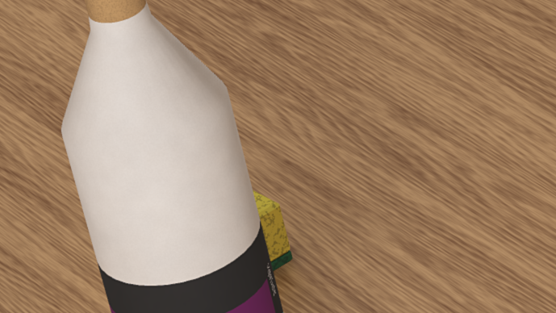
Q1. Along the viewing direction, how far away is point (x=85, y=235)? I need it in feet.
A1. 7.6 feet.

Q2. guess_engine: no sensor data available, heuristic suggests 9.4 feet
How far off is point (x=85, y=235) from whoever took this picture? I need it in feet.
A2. 7.6 feet.

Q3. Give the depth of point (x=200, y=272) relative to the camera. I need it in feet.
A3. 6.5 feet.

